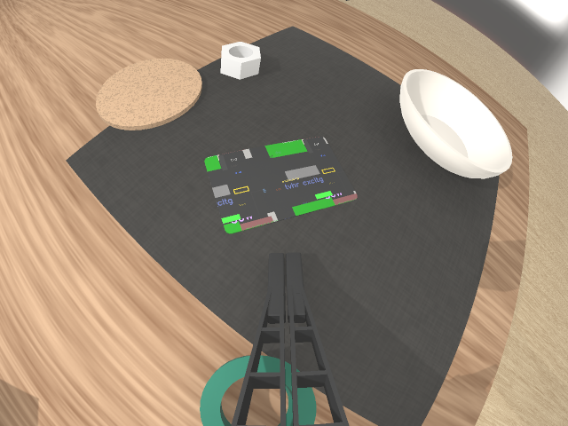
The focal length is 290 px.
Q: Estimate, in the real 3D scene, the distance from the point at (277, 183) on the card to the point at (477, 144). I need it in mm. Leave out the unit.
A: 199
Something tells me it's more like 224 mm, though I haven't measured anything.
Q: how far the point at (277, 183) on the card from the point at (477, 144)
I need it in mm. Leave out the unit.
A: 199
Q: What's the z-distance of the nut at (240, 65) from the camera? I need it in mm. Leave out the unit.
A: 204
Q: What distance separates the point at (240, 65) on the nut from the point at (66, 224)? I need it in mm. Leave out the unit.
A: 169
